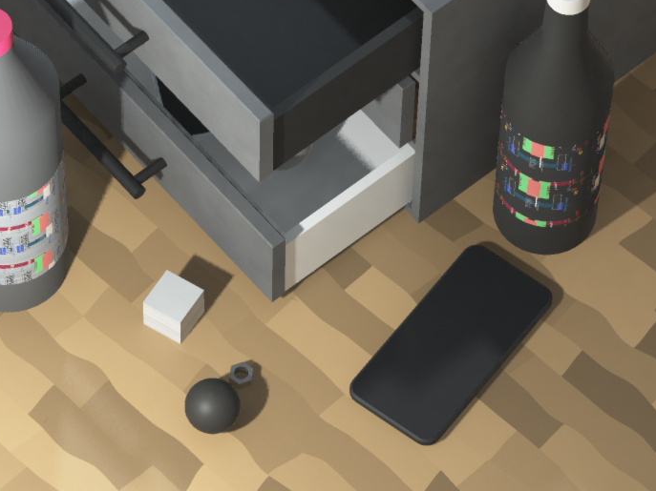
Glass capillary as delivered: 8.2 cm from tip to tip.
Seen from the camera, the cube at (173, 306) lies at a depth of 330 cm.
